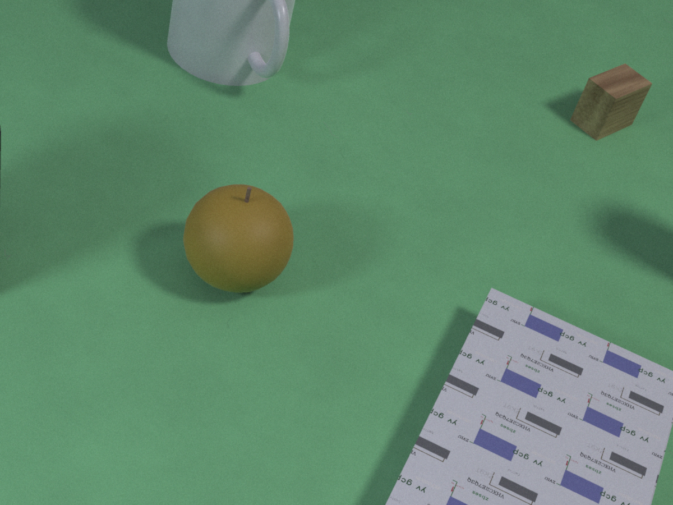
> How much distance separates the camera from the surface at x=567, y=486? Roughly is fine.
approximately 0.62 meters
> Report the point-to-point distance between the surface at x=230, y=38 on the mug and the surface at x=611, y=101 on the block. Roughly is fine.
approximately 0.29 meters
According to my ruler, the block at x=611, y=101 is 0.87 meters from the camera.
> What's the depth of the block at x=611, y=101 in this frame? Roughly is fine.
0.87 meters
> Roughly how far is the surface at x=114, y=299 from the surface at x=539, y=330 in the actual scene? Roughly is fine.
approximately 0.25 meters
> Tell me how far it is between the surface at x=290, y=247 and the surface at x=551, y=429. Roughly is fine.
approximately 0.18 meters
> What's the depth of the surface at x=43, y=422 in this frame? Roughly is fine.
approximately 0.6 meters
